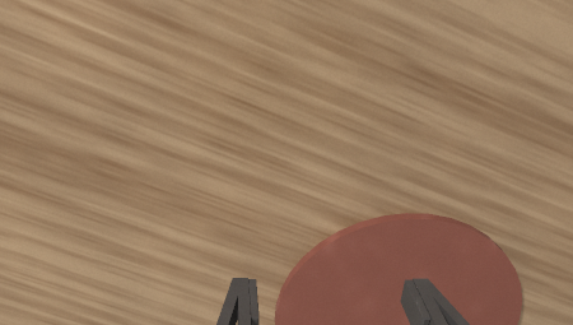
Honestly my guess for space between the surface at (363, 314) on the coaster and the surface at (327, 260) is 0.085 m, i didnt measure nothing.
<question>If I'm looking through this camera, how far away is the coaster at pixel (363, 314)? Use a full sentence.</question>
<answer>The coaster at pixel (363, 314) is at a depth of 0.22 m.</answer>
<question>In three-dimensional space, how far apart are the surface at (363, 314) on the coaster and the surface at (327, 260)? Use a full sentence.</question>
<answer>The segment joining the surface at (363, 314) on the coaster and the surface at (327, 260) has a length of 0.031 m.</answer>
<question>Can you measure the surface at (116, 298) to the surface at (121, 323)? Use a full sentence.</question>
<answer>As the crow flies, the surface at (116, 298) to the surface at (121, 323) is 0.013 m.</answer>
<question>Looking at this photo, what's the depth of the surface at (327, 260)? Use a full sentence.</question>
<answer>The surface at (327, 260) is at a depth of 0.207 m.</answer>
